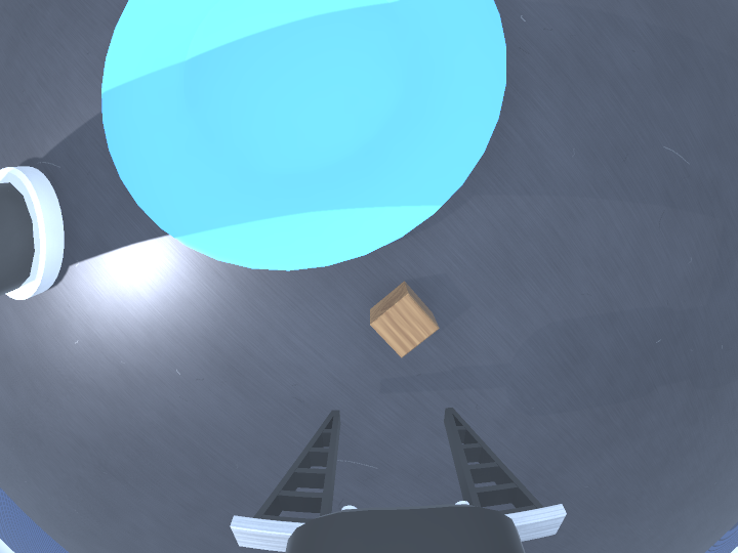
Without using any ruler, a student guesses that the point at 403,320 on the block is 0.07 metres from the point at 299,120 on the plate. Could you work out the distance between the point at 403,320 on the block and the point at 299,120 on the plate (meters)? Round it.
0.1
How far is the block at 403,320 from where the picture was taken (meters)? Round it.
0.16
